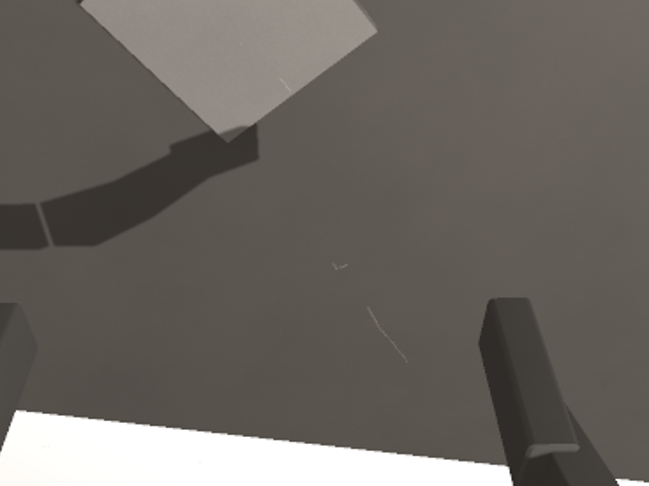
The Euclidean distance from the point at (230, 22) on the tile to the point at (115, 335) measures 14.1 cm.
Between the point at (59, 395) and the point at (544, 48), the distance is 23.5 cm.
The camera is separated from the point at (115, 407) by 30.5 cm.
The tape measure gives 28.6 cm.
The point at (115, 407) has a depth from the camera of 28.6 cm.
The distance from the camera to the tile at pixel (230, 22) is 17.3 cm.
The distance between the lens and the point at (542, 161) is 20.7 cm.
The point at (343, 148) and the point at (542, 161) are 5.8 cm apart.
